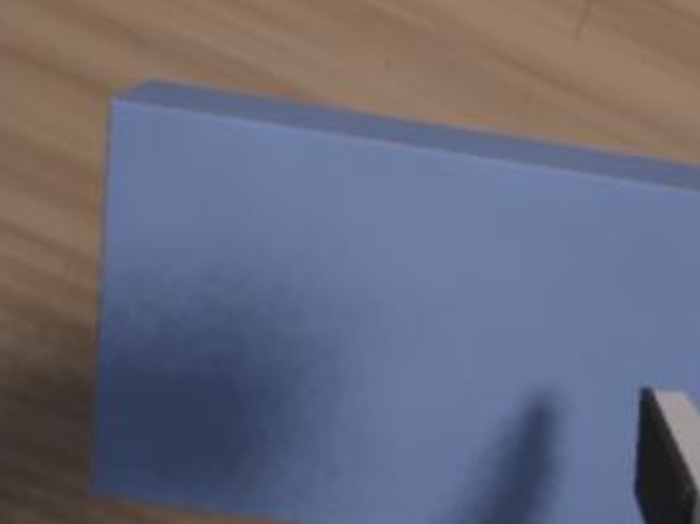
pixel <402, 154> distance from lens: 14.8 cm
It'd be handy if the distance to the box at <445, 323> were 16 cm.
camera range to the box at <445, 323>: 15.8 cm
